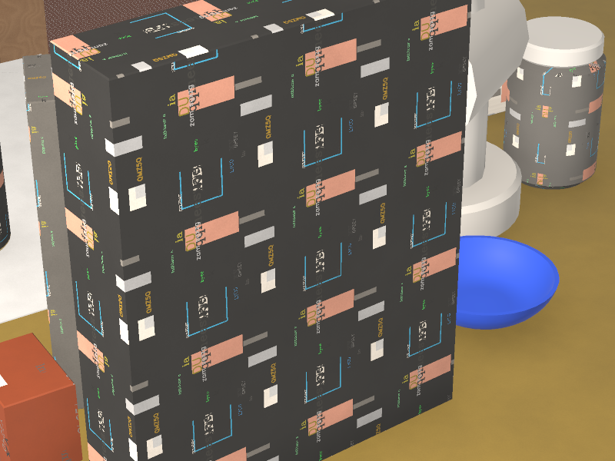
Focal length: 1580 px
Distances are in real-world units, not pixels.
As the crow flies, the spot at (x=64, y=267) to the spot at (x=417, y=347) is 22 cm.
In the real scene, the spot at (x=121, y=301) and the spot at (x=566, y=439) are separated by 31 cm, point to point.
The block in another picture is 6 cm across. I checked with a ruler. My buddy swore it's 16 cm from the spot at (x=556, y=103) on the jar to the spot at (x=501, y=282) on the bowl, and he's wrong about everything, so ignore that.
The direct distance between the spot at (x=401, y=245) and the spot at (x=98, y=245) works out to 19 cm.
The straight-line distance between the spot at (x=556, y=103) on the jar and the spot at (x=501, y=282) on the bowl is 17 cm.
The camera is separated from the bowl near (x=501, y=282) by 111 cm.
